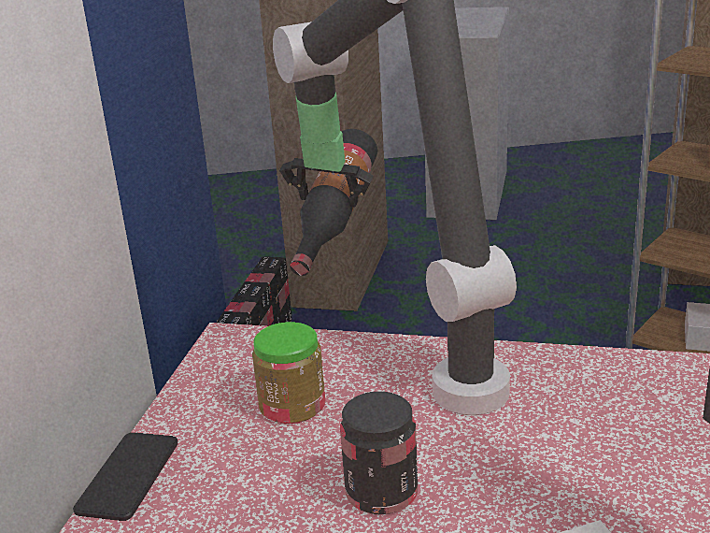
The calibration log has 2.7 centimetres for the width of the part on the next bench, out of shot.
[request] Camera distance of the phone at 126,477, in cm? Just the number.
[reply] 105.6
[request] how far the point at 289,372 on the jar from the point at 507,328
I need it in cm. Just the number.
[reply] 169.3
